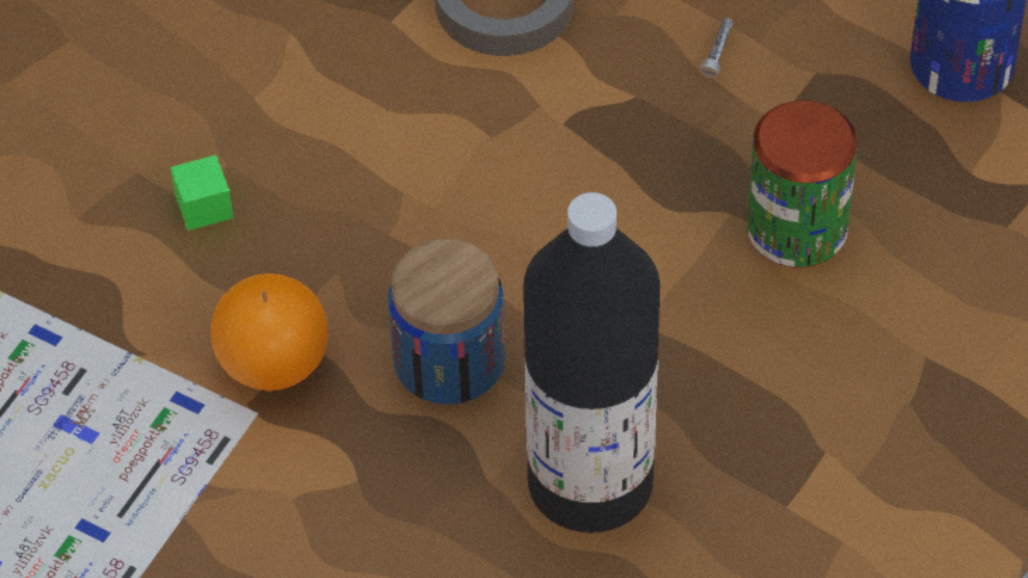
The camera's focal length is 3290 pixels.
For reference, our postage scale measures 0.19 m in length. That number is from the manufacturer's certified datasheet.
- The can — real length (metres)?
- Around 0.12 m long.
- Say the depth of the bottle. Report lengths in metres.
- The bottle sits about 2.11 m away.
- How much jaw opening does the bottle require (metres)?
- 0.08 m, roughly.
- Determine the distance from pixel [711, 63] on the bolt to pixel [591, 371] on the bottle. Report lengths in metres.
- Approximately 0.46 m.
